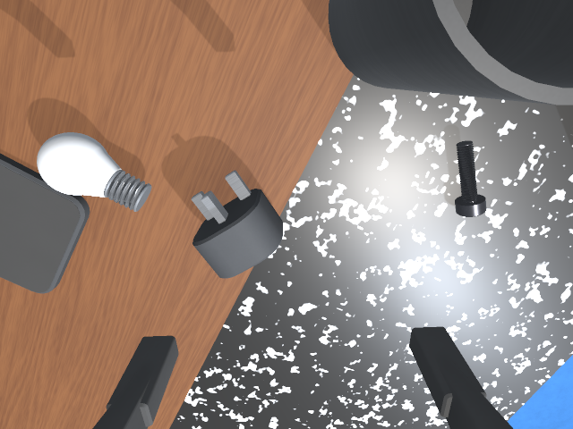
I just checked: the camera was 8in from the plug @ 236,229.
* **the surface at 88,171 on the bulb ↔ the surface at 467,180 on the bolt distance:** 10in
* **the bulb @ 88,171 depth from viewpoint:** 8in
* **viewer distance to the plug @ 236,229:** 8in
